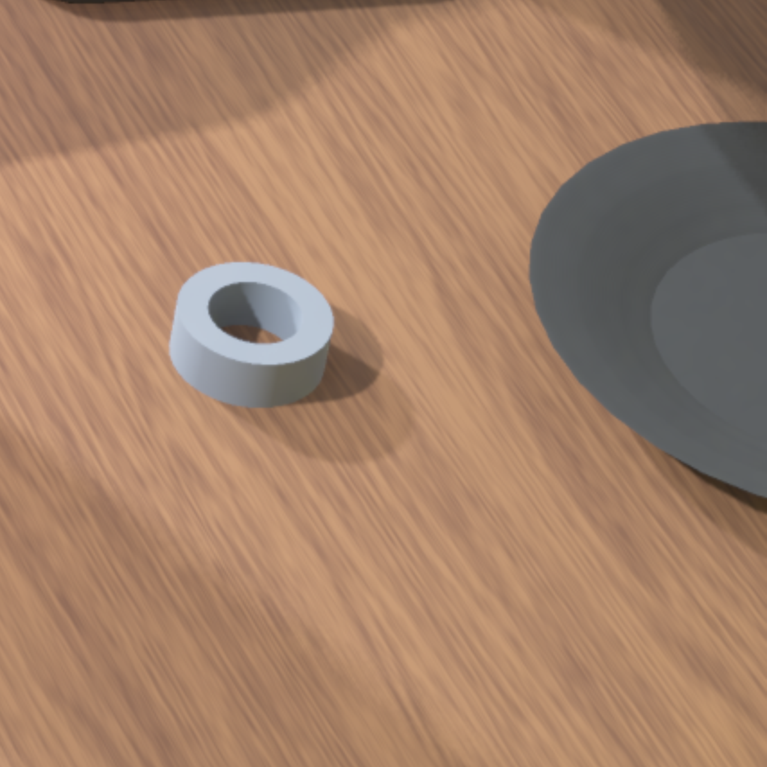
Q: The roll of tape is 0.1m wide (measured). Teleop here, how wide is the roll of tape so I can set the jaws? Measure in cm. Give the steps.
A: Physical span ≈ 10.0 cm (your figure)
No estimate is needed, so the answer is 10.0 cm.
